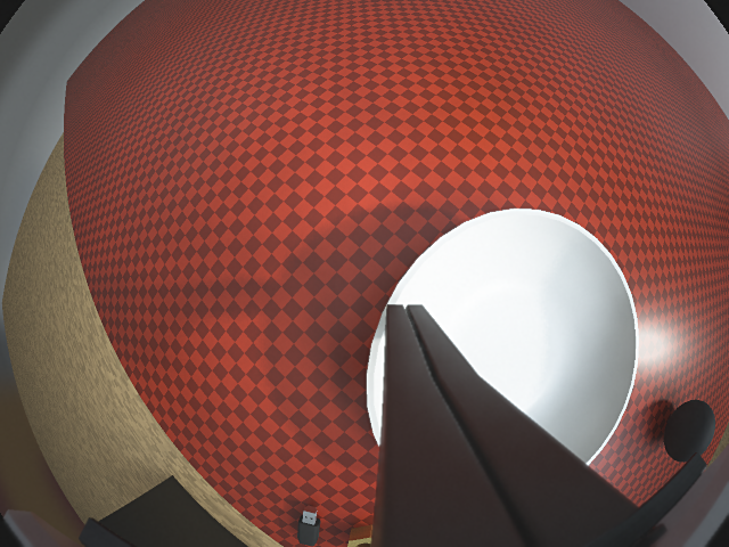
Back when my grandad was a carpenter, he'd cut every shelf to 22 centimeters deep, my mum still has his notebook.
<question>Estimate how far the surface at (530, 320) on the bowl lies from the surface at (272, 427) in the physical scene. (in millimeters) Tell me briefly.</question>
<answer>approx 165 mm</answer>
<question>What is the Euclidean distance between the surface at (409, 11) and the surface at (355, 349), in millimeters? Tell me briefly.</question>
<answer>Approximately 314 mm.</answer>
